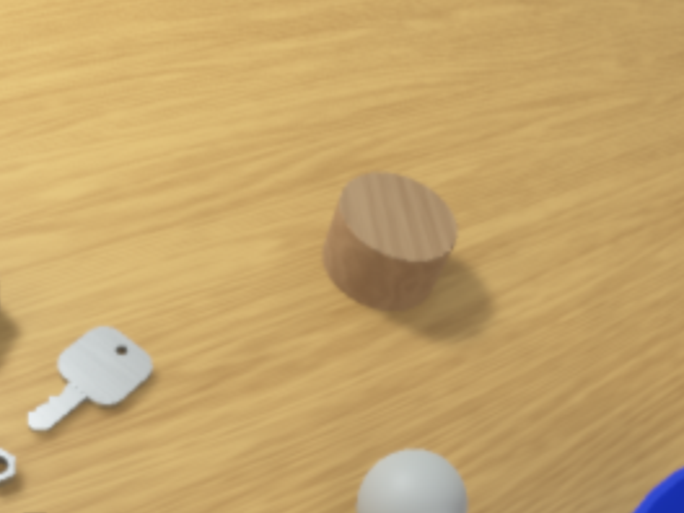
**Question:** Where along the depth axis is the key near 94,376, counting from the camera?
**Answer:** 0.248 m

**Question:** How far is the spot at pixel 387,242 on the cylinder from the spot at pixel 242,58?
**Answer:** 0.15 m

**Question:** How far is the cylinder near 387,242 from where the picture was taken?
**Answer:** 0.289 m

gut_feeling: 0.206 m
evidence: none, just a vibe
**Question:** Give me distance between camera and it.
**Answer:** 0.289 m

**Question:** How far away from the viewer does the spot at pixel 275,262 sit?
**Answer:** 0.306 m

